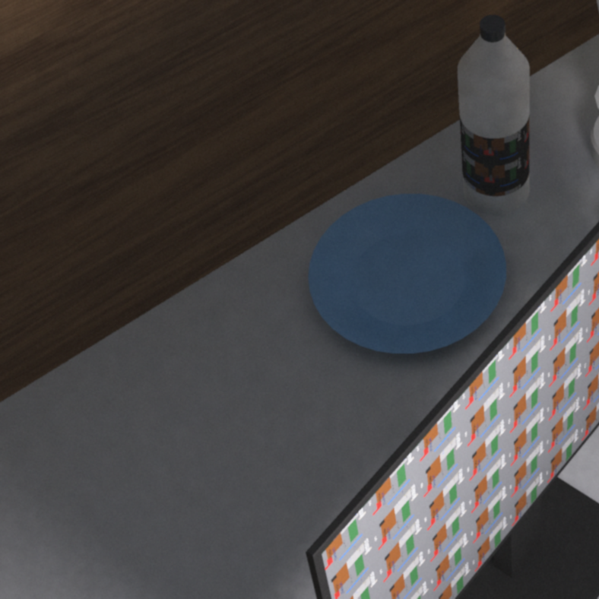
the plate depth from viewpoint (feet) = 7.1
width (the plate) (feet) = 0.8
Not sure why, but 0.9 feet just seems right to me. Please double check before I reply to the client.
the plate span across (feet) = 0.8
